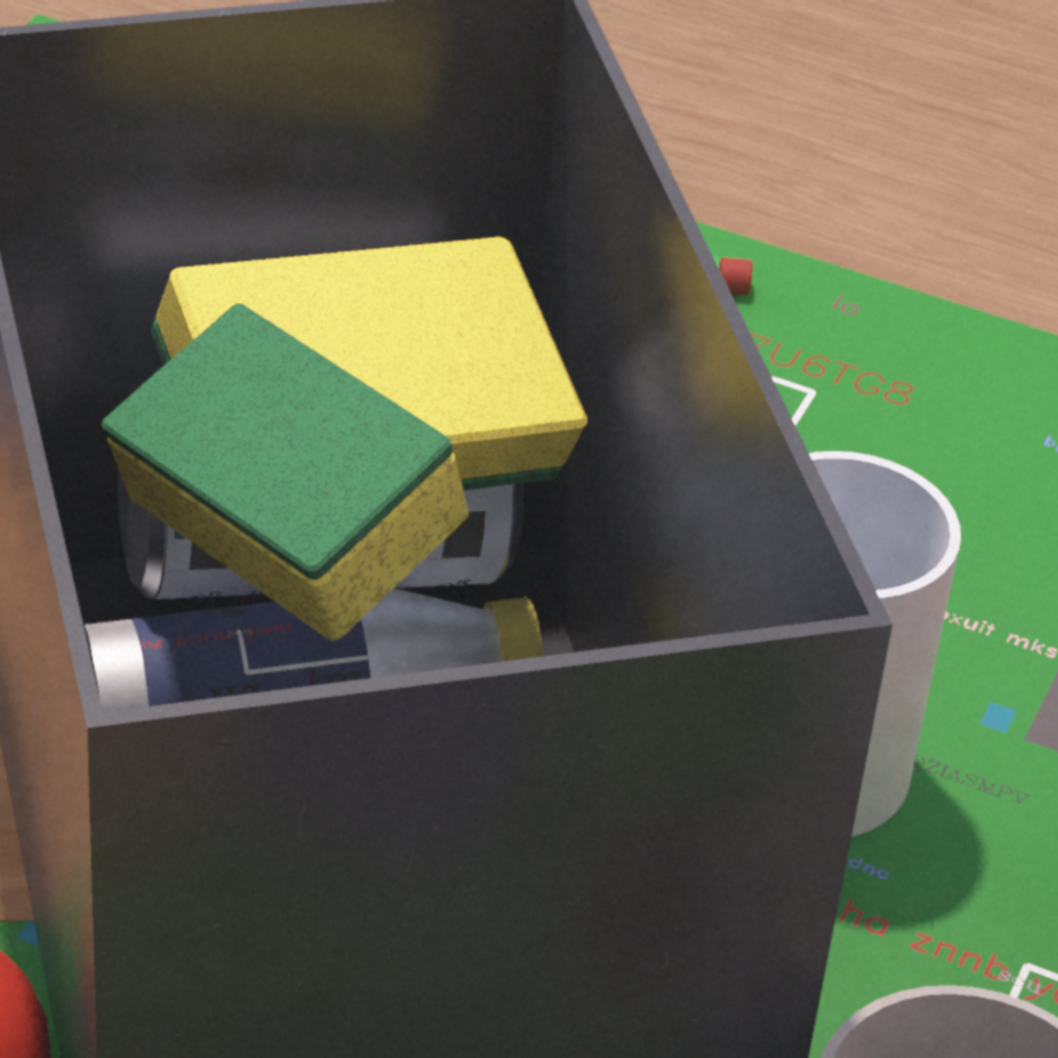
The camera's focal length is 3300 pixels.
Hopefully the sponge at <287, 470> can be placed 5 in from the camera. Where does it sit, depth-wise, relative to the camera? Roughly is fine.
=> Along the camera's viewing axis, the sponge at <287, 470> is 35 in out.
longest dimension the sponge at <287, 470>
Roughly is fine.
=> The span of the sponge at <287, 470> along its longest direction is 4 in.
